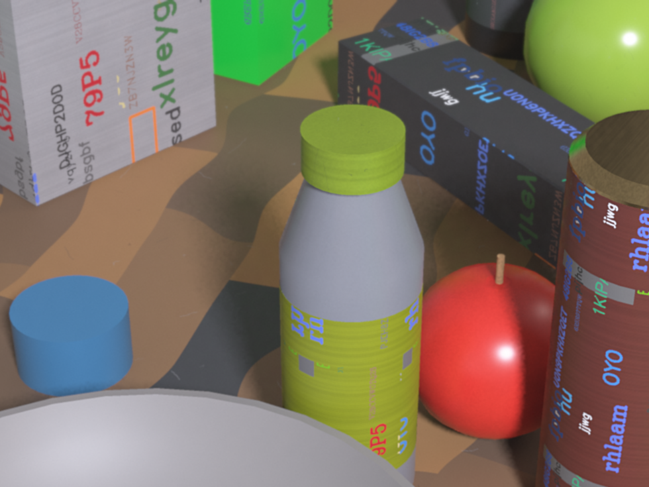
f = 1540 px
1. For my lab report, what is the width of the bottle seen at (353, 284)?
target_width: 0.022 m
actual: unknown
About 0.042 m
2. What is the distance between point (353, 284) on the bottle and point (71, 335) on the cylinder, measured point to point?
About 0.134 m
